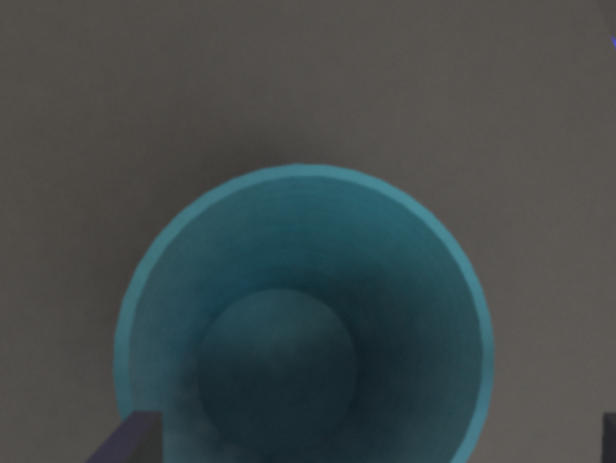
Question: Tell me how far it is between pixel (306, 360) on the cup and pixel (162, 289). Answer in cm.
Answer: I get 9 cm.

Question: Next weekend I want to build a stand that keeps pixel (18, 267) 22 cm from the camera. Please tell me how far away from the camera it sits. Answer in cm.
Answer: Looks like 24 cm.

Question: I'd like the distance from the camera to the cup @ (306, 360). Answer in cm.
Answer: The camera is 24 cm from the cup @ (306, 360).

